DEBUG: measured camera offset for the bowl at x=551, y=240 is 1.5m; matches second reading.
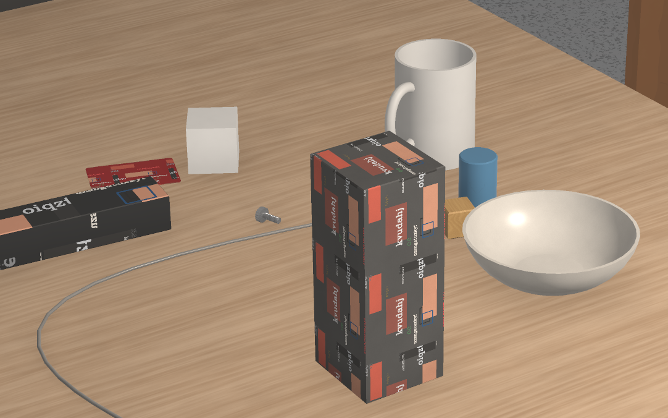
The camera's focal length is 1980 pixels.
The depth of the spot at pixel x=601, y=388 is 1.33m.
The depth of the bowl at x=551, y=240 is 1.5m.
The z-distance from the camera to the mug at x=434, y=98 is 1.59m.
